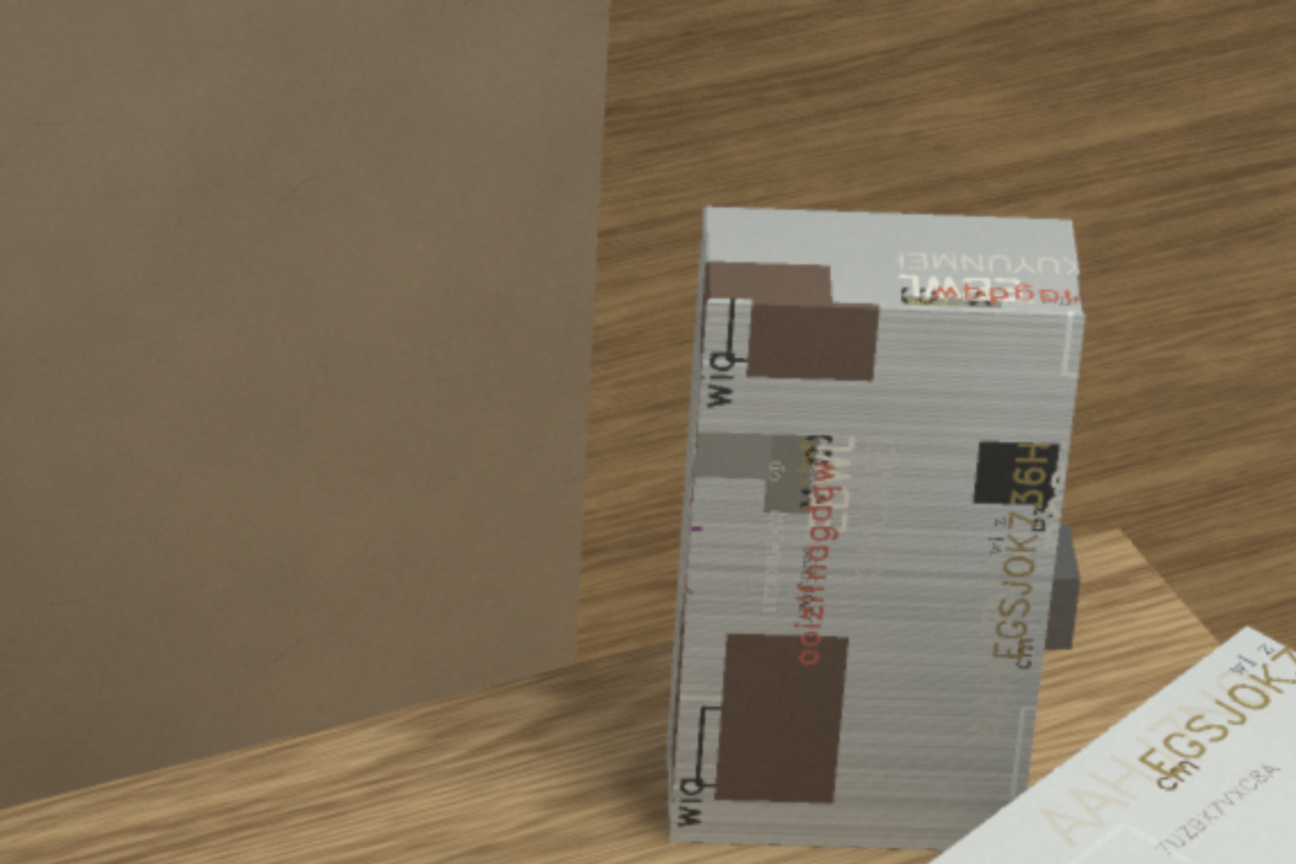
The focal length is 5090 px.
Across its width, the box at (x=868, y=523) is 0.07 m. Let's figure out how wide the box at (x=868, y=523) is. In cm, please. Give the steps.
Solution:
Real size ≈ 7.0 cm (your figure)
No estimate is needed, so the answer is 7.0 cm.
